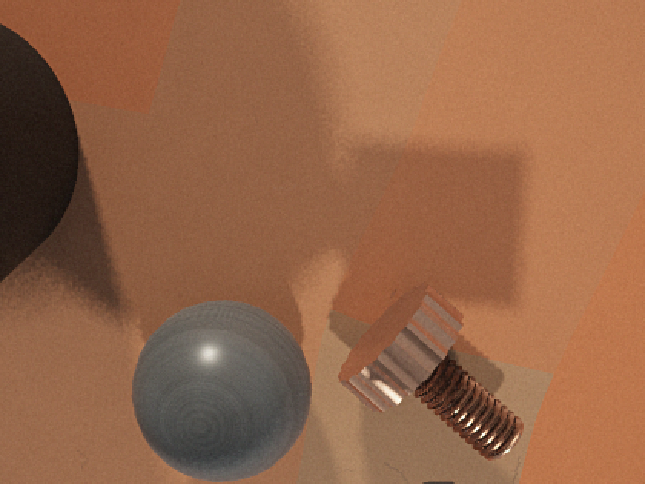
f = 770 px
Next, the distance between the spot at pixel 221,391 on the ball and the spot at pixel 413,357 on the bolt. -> approximately 3.9 cm
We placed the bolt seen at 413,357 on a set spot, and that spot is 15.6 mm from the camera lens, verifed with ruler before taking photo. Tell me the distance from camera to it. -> It looks closer to 15.6 cm, so I'd double-check that 15.6 mm.
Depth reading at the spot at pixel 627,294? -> approximately 17.8 cm
